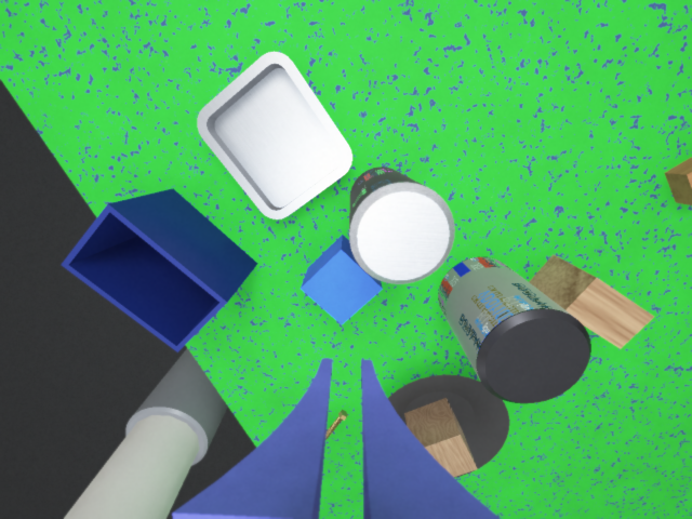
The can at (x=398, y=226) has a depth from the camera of 15.8 cm.
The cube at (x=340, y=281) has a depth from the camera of 26.2 cm.
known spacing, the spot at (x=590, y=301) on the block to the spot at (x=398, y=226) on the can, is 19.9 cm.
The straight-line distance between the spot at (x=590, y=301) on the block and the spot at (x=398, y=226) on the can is 19.9 cm.
